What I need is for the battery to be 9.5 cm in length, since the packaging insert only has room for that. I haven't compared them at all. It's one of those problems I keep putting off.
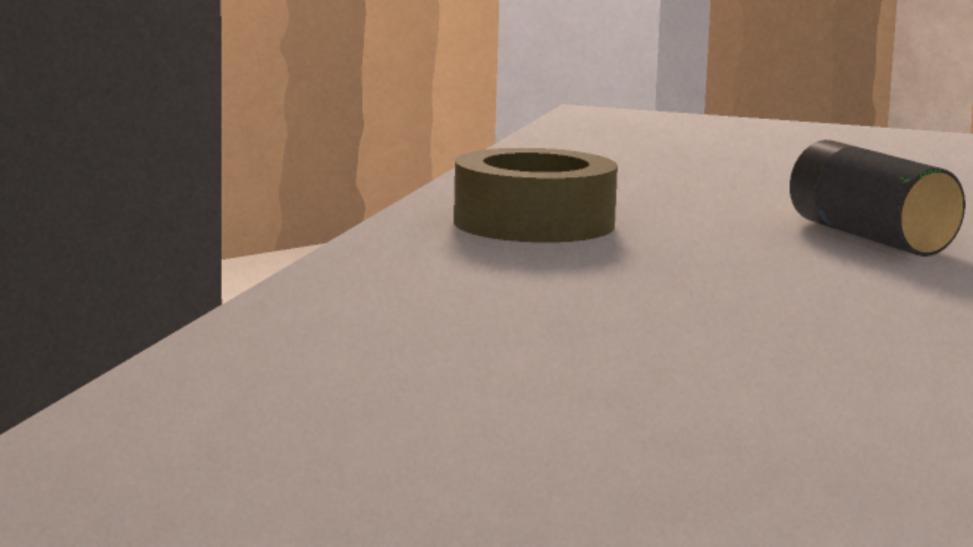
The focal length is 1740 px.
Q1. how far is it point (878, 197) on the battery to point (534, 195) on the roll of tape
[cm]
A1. 9.9

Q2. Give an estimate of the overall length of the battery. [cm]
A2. 5.4

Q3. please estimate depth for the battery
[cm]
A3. 49.9

